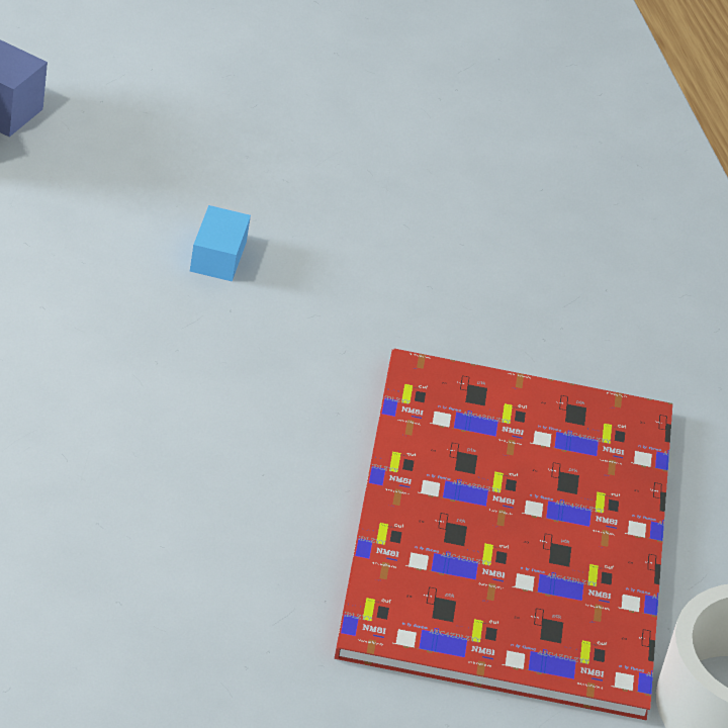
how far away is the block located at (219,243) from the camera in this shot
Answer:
about 178 cm
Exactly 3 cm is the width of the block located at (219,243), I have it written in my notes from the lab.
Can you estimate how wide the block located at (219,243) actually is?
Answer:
3 cm
